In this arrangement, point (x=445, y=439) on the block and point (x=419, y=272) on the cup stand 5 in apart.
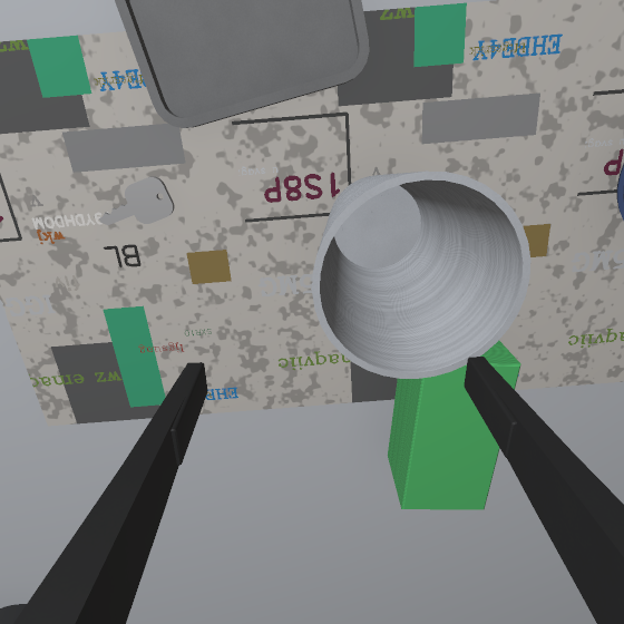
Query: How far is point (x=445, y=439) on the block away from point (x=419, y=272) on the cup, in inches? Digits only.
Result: 5
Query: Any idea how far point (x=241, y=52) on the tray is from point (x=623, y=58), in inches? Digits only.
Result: 10
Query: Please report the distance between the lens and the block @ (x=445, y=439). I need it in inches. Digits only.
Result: 13
